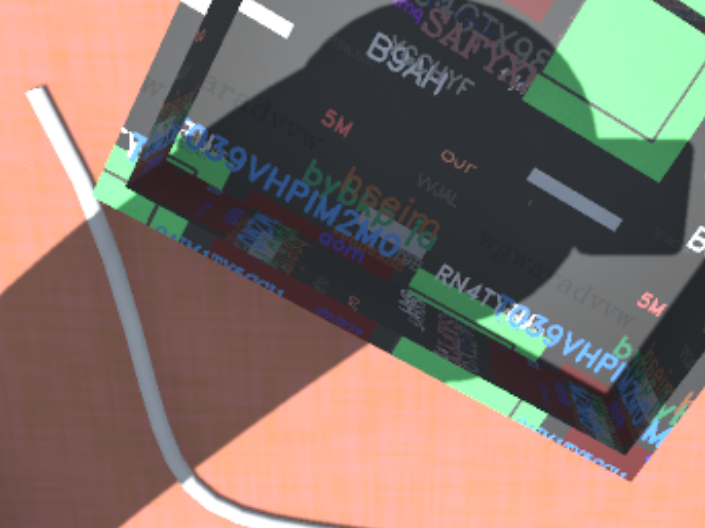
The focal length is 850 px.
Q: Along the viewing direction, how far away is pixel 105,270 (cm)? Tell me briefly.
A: Close to 24.4 centimeters.
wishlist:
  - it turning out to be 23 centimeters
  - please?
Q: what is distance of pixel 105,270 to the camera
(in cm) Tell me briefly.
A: Estimated at 24.4 centimeters.
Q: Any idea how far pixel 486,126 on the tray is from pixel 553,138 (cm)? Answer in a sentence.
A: I'd say 1.8 centimeters.
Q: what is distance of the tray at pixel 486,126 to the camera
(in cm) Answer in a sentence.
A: It's 21.7 centimeters away.
